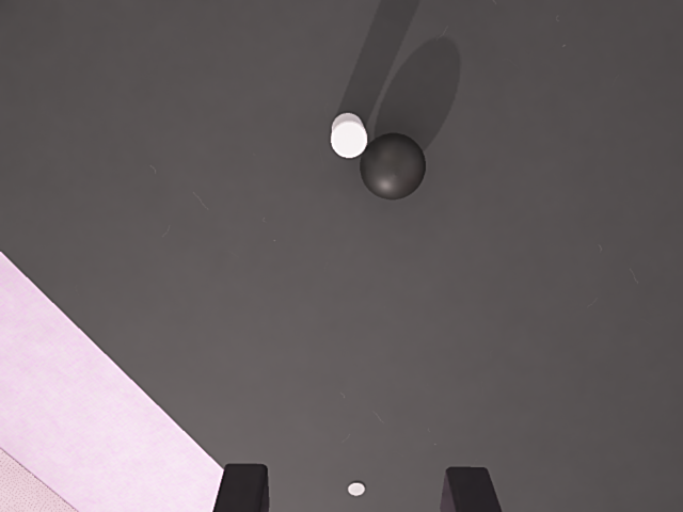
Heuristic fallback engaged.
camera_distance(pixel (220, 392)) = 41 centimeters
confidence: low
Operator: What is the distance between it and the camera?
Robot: I'd estimate 54.1 centimeters.
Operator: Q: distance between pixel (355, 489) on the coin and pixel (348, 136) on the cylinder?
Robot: Estimated: 43.2 centimeters.
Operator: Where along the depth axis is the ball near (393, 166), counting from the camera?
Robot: It's roughly 39.4 centimeters from the lens.
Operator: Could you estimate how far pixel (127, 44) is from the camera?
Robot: Looks like 41 centimeters.
